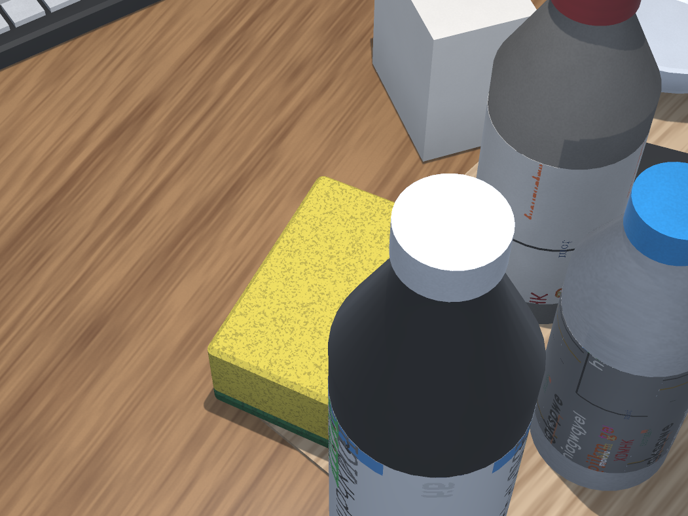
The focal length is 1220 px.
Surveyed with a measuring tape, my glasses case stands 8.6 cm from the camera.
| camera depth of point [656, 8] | 61.4 cm |
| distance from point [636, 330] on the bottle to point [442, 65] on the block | 17.4 cm |
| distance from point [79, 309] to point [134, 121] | 10.8 cm |
